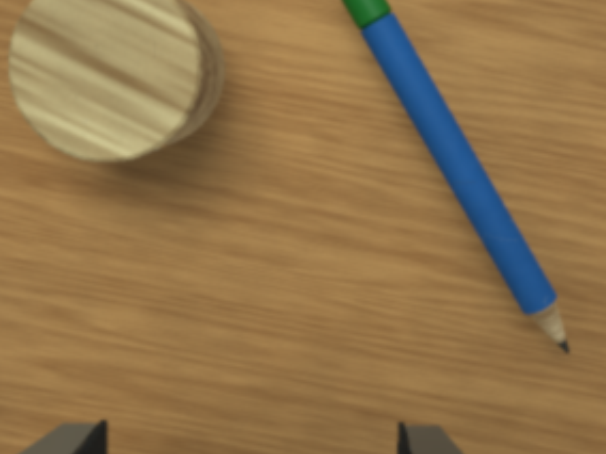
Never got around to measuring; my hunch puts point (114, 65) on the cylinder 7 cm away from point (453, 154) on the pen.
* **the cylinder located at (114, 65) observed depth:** 15 cm
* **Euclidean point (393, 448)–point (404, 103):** 9 cm
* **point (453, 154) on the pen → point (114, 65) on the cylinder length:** 8 cm
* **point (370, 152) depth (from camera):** 19 cm
